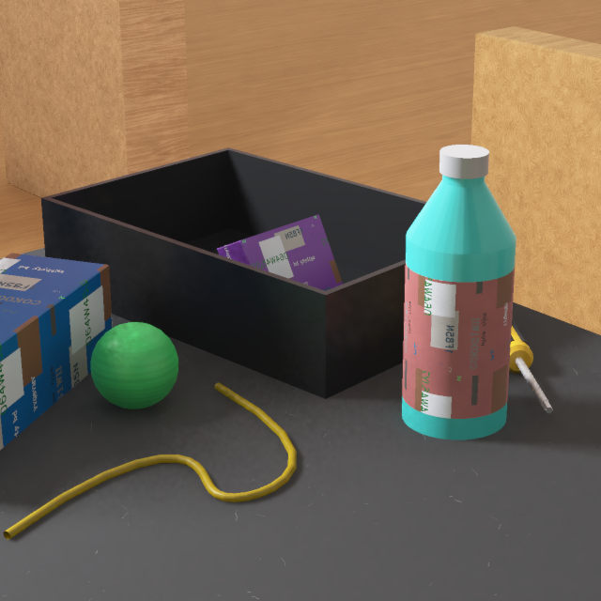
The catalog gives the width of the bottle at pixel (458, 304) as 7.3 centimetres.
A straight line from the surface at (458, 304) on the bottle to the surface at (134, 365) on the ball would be 22.9 centimetres long.
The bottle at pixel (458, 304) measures 7.3 centimetres across.
